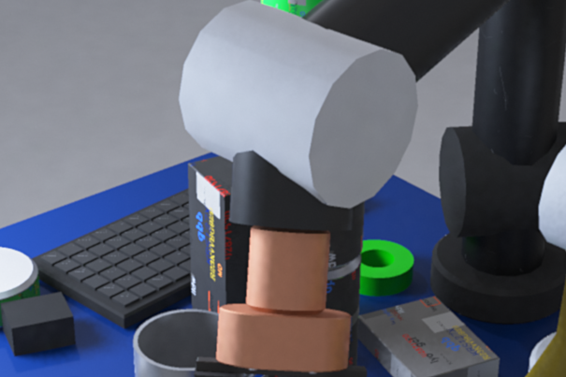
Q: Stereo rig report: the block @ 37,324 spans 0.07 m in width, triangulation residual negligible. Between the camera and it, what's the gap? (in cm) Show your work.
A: Actual size ~ 7.0 cm (as stated)
Edge pixels: (4, 330), (73, 316)
Apparent size = sqrt((73 - 4)**2 + (330 - 316)**2) = 70 px
Focal length ~ 1500 px
Distance = focal length * actual size / apparent size = 1500 * 7.0 / 70 = 150.0 cm
